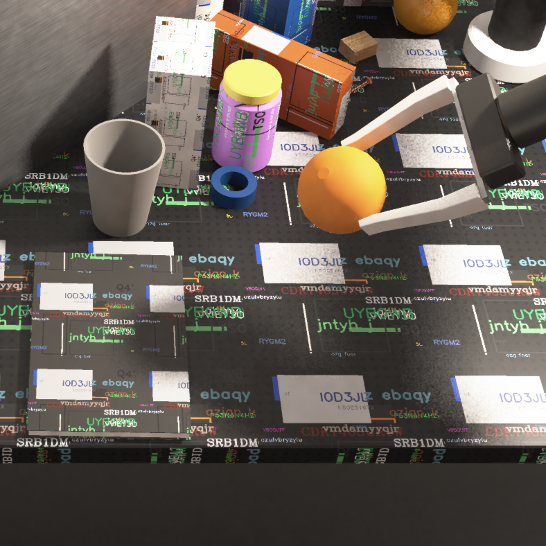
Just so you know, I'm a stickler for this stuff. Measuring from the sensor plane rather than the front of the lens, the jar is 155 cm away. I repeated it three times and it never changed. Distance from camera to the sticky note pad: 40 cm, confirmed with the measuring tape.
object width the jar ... 7 cm
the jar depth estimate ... 155 cm
